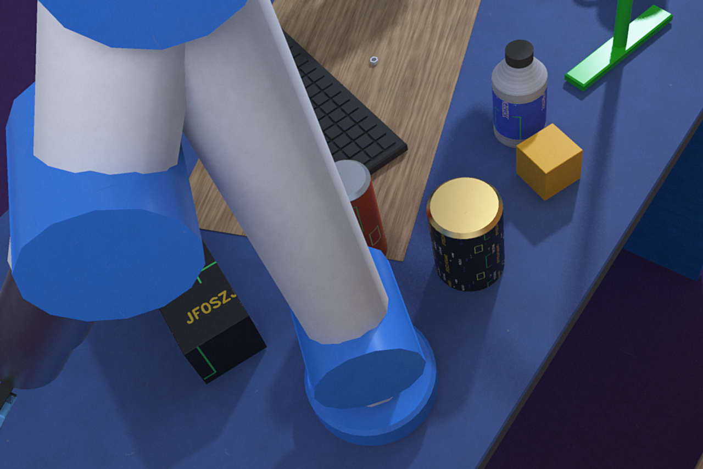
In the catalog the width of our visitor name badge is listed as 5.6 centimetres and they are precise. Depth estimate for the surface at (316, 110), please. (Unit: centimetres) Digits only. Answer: 103.3
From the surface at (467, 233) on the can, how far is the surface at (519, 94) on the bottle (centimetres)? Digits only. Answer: 19.9
